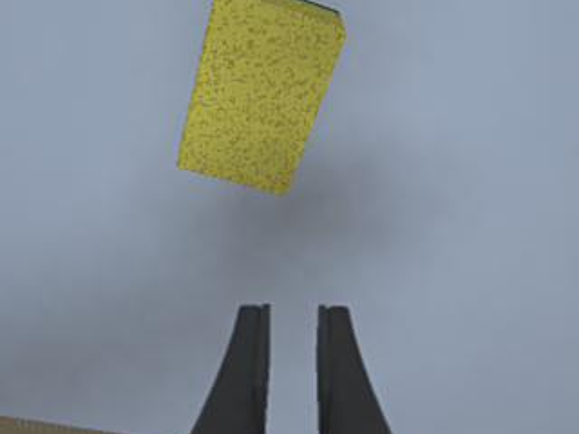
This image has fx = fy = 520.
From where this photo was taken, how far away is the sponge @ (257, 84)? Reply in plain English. Approximately 28.3 cm.
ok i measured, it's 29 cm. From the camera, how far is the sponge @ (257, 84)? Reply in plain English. Depth: 29 cm.
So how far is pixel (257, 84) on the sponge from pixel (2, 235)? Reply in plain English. I get 24.7 cm.
